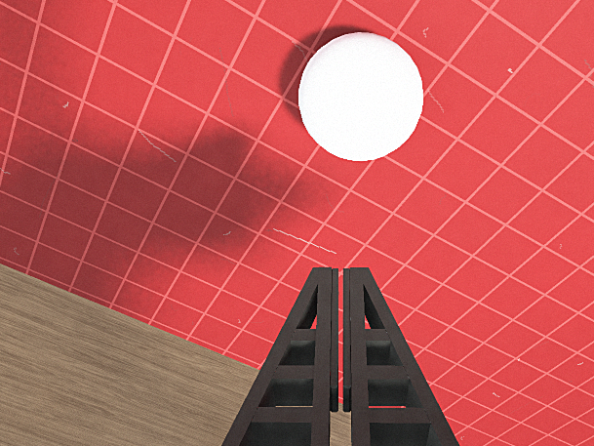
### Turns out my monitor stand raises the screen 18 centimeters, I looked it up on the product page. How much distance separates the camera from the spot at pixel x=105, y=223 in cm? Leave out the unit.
27

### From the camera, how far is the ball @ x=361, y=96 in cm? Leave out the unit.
16.8

